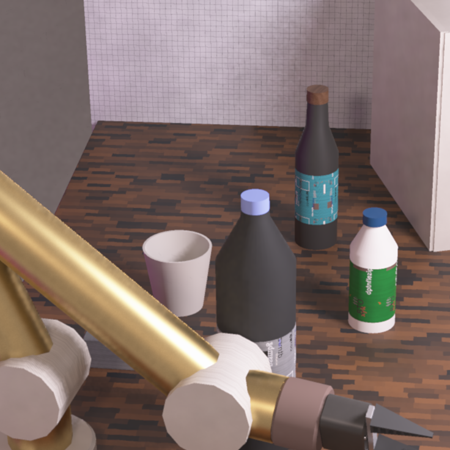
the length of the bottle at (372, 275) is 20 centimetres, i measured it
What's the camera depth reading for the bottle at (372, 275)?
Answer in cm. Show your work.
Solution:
Real span = 20.0 cm (as stated)
Opposite edges: (371, 332), (374, 207)
Span in pixels = sqrt((374 - 371)^2 + (332 - 207)^2) = 125 px
Focal length ≈ 1590 px
Distance = focal length * real span / span in pixels = 1590 * 20.0 / 125 = 254.4 cm
